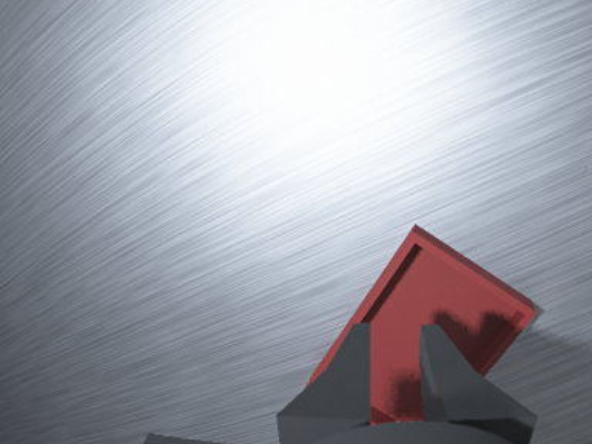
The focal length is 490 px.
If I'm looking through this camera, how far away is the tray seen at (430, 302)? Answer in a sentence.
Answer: The distance from the camera to the tray seen at (430, 302) is 22.6 cm.
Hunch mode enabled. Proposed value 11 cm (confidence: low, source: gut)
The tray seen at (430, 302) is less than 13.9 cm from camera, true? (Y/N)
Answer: N
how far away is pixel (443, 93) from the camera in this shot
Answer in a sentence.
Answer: Relative to the camera, pixel (443, 93) sits at a depth of 20.6 cm.
